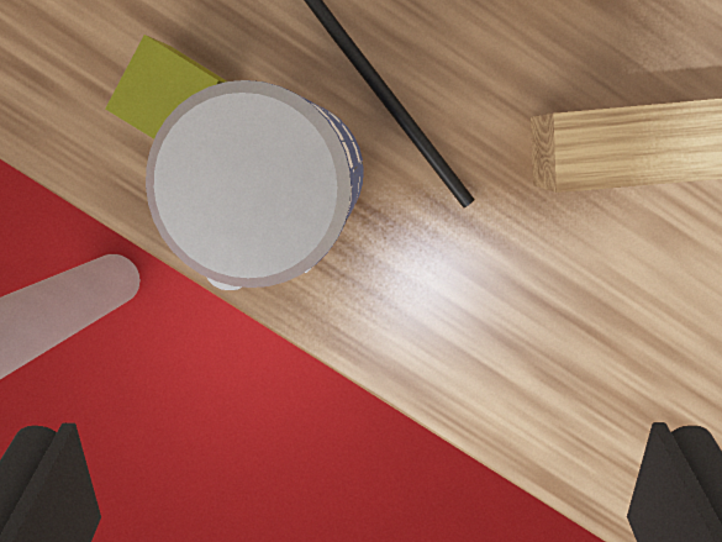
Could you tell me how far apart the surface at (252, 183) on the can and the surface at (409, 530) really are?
Around 1197 mm, point to point.
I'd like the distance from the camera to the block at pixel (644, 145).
Depth: 282 mm.
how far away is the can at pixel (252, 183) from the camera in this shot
Estimated at 216 mm.
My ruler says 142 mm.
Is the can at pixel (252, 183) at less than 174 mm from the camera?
yes
